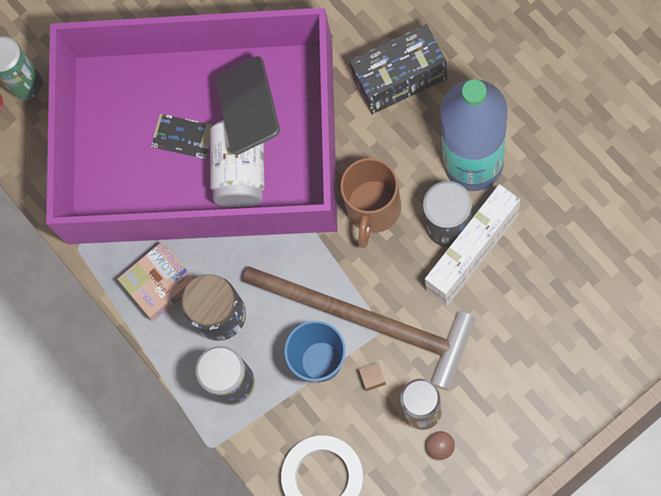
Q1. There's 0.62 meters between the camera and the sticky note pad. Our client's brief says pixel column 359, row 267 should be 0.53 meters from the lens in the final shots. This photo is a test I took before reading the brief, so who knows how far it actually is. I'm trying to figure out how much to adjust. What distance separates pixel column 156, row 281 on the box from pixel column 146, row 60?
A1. approx 0.35 meters

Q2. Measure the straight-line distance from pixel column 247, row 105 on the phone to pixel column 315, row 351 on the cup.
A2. 0.36 meters or so.

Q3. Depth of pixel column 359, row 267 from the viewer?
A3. I'd estimate 2.23 meters.

